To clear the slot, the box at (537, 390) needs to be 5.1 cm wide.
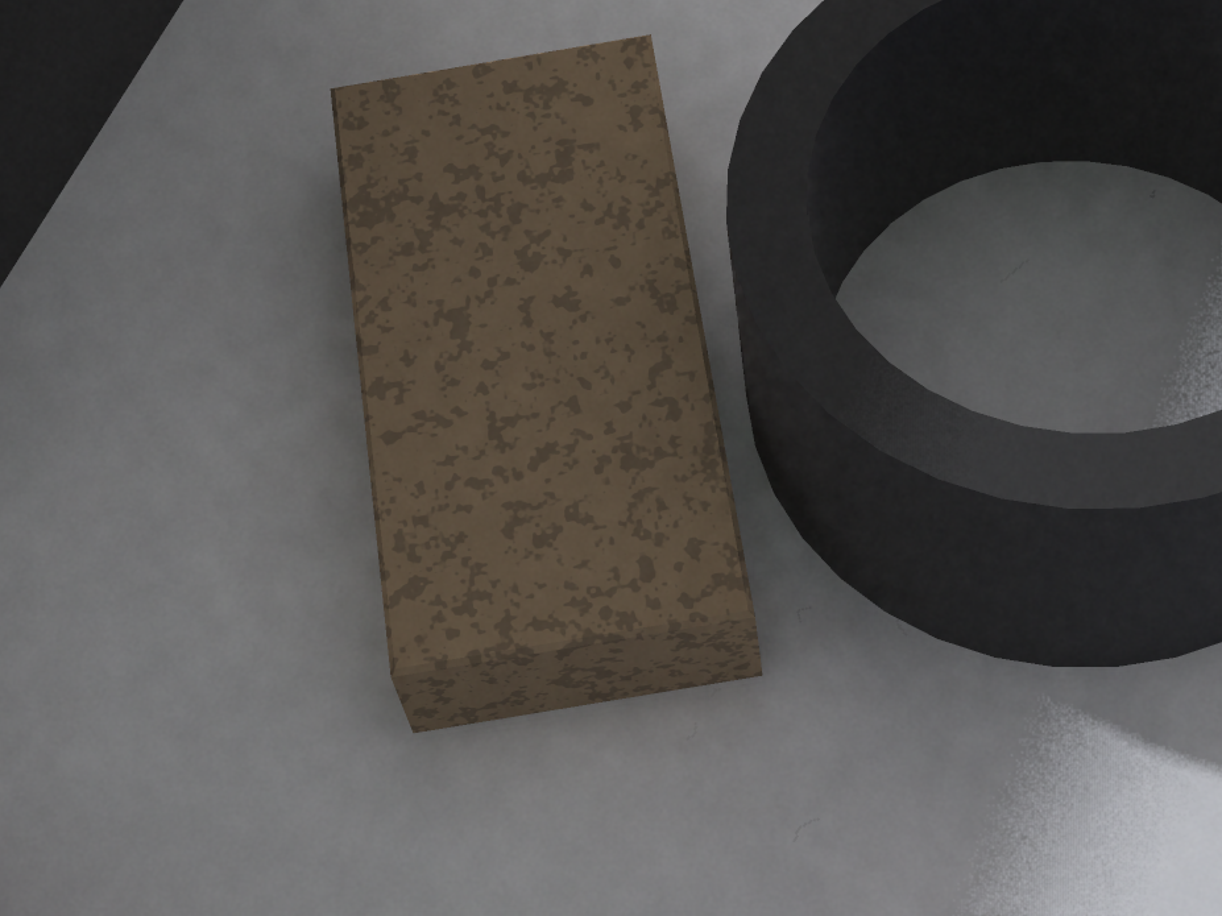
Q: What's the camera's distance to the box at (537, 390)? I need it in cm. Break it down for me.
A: Actual size ≈ 5.0 cm
Endpoints: (364, 412), (707, 354)
Size in the image = √((707 − 364)² + (412 − 354)²) = 348 px
Focal length ≈ 2800 px
Depth = focal length × actual size ÷ size in the image = 2800 × 5.0 ÷ 348 = 40.2 cm
